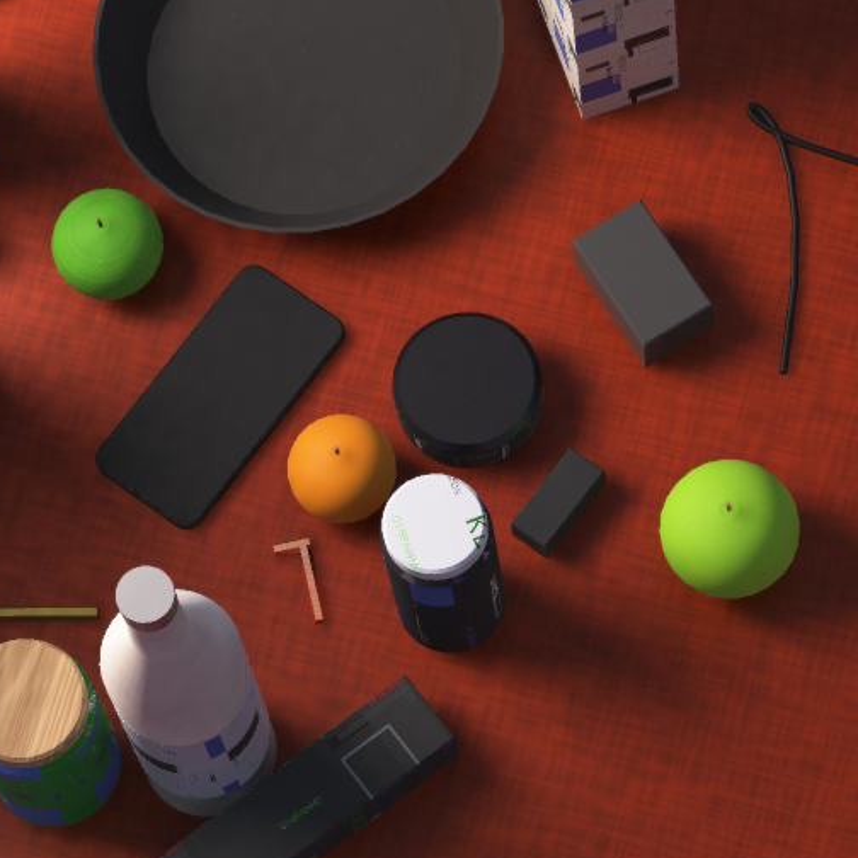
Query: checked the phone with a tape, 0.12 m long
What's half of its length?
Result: 0.06 m.
